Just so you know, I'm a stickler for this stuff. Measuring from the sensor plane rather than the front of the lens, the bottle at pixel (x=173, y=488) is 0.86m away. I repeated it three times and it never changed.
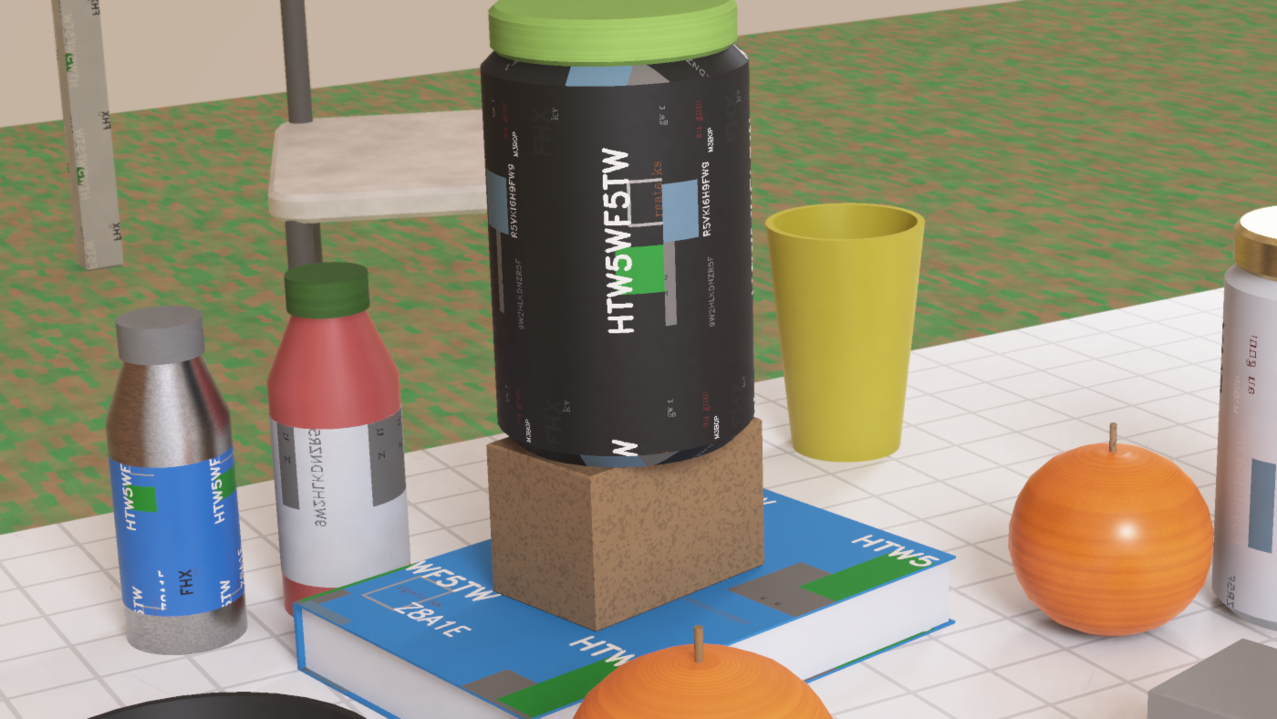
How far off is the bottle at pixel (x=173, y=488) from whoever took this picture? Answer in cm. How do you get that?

Distance from the camera ≈ 86.0 cm (your figure)
No estimate is needed, so the answer is 86.0 cm.
